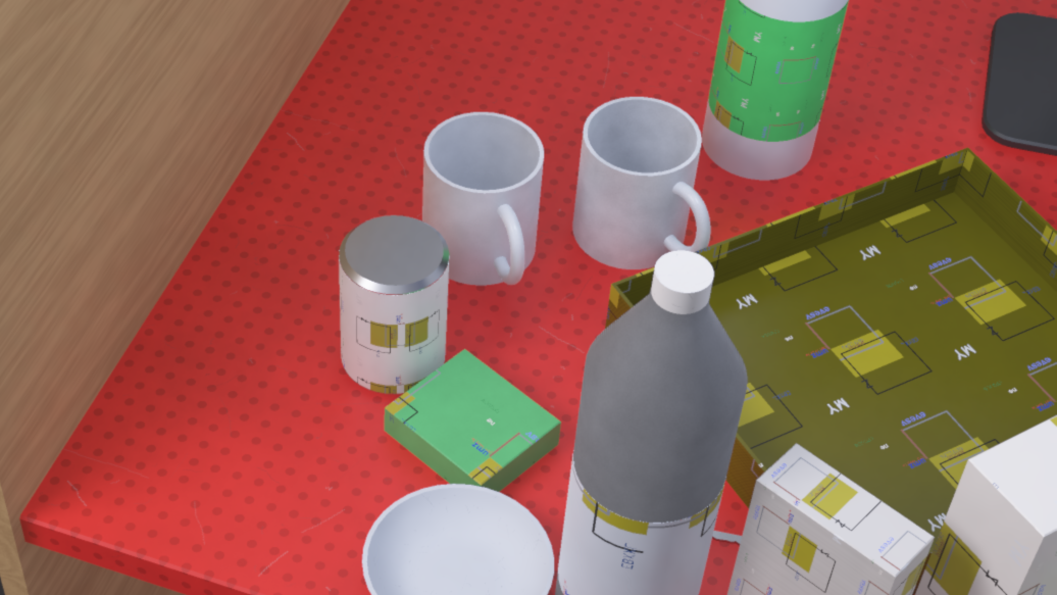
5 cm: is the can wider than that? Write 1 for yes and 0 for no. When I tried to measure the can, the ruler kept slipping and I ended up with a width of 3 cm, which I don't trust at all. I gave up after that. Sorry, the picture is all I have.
1
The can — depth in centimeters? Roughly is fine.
121 cm from the camera.
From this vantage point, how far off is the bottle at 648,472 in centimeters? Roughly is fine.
The depth is 99 cm.
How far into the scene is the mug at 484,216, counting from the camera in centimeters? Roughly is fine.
The mug at 484,216 sits about 130 cm away.
